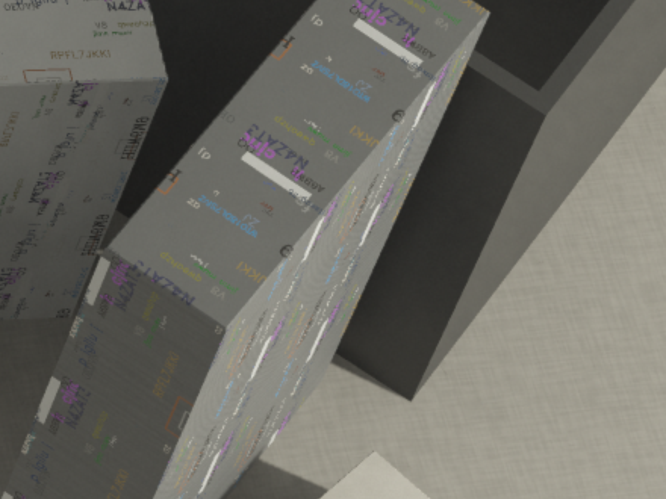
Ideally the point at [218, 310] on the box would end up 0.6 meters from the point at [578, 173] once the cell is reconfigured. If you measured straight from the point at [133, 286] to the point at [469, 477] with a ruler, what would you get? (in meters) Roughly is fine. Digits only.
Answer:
0.4
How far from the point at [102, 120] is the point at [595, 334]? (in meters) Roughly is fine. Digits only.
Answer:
0.3
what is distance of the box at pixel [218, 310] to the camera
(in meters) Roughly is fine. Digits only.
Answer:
3.5
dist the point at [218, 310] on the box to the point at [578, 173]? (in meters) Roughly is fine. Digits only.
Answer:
0.4
